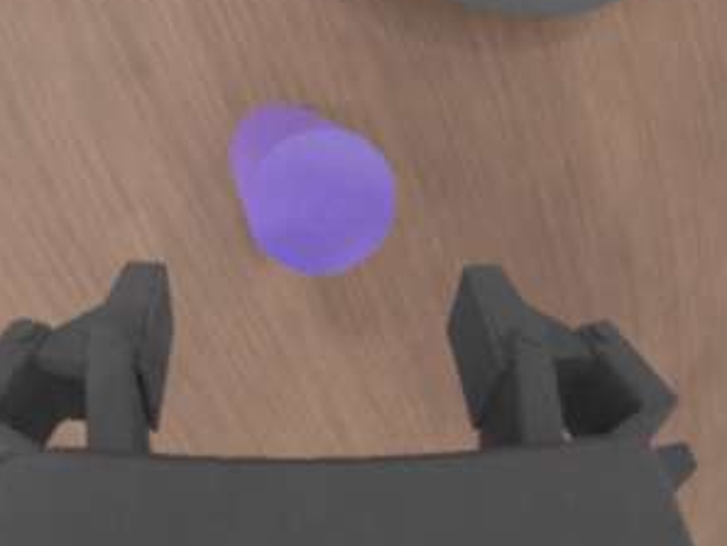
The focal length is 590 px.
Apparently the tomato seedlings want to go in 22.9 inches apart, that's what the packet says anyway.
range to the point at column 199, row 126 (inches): 8.1
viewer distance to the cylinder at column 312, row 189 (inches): 5.8
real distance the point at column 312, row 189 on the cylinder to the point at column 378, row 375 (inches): 5.4
